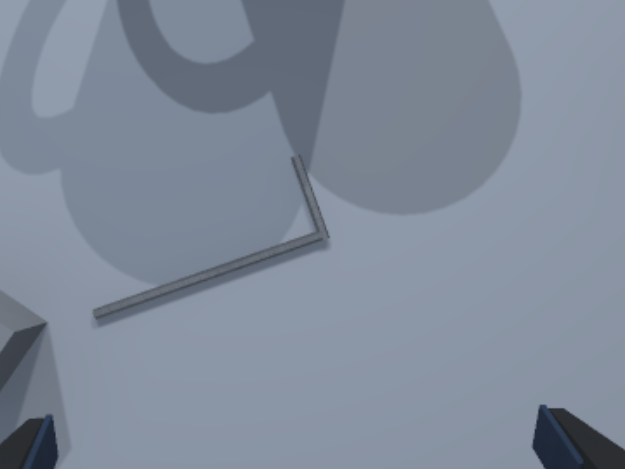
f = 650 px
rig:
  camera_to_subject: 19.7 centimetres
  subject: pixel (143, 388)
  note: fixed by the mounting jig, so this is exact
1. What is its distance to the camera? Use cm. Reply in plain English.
Depth: 19.7 centimetres.
